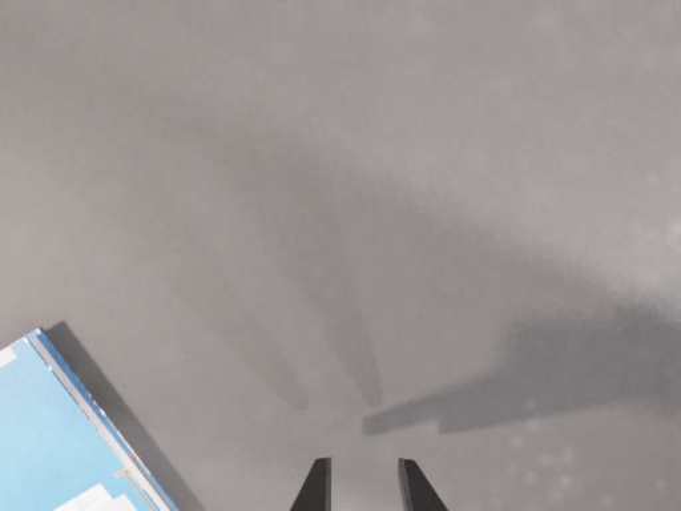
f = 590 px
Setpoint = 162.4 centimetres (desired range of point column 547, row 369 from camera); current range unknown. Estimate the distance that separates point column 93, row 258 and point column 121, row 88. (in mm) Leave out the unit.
51
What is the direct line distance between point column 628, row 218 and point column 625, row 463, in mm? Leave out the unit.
85
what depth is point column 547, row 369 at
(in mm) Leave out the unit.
195
